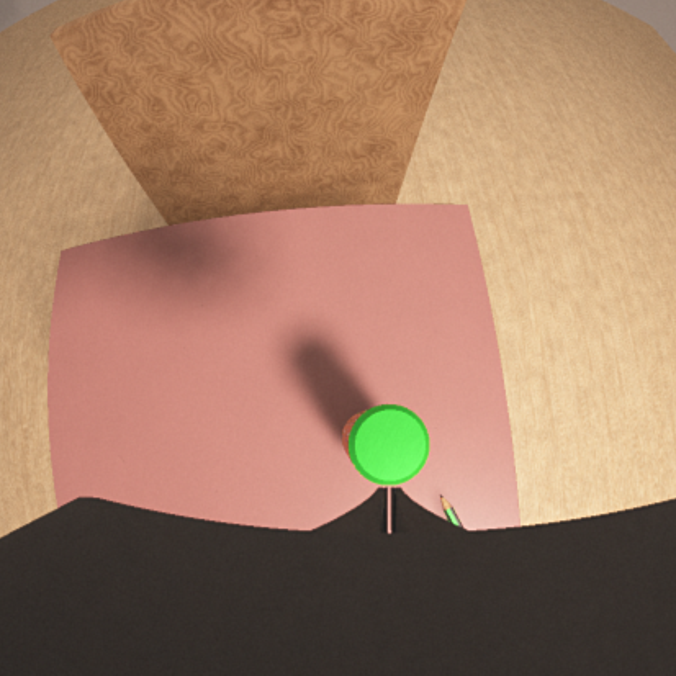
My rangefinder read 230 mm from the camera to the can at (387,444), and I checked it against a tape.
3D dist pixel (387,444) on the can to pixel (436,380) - 167 mm
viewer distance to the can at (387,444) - 230 mm
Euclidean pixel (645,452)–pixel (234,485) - 1796 mm
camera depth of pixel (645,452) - 1236 mm
